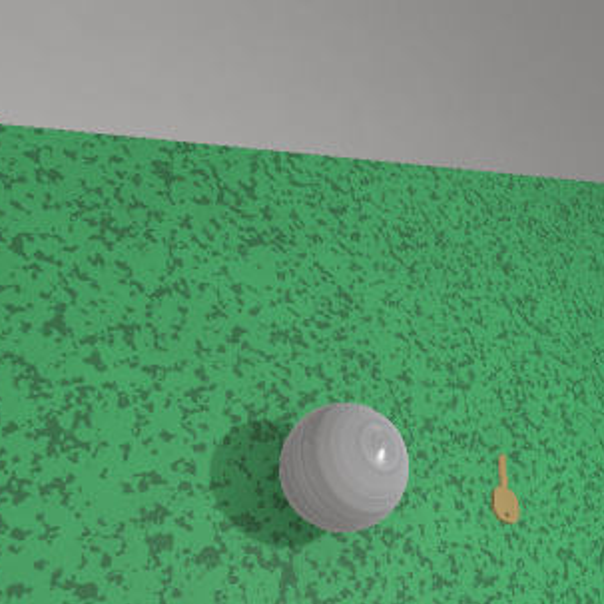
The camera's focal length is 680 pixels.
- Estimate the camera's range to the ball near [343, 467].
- 0.312 metres
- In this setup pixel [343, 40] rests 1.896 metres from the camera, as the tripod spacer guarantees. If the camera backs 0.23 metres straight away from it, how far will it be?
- 2.126 metres
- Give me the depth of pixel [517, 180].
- 0.684 metres
